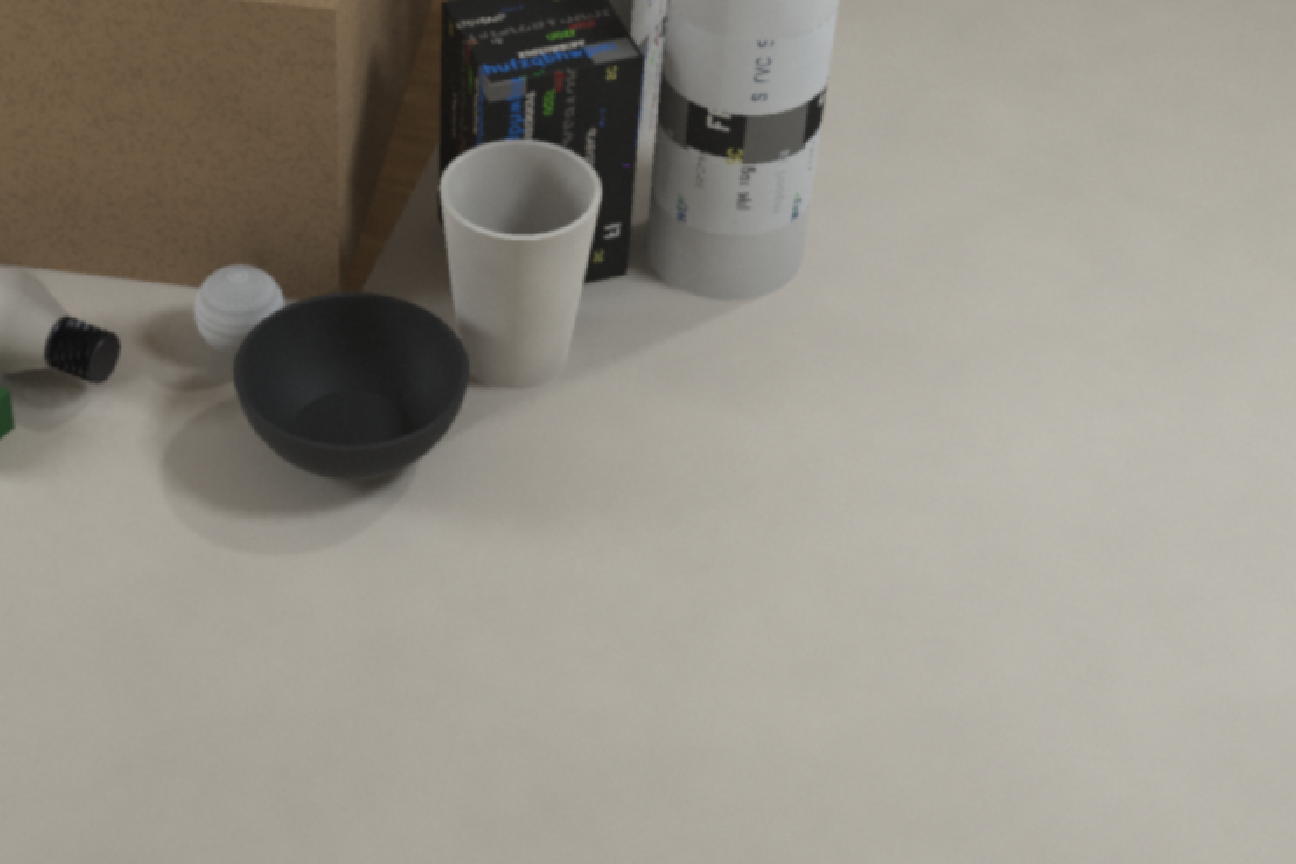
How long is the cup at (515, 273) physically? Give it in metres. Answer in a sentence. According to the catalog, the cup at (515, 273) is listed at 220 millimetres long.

Along its longest axis, the cup at (515, 273) measures 0.22 m.

